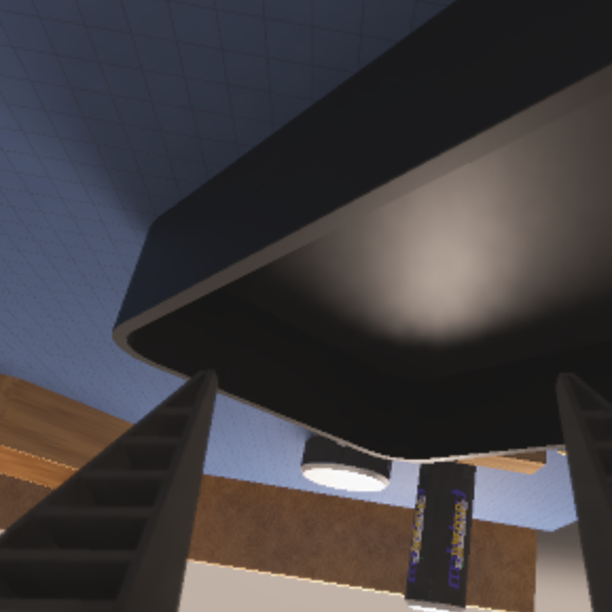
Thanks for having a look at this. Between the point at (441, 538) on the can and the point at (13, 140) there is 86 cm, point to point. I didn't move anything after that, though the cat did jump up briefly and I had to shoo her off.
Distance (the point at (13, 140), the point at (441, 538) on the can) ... 86 cm
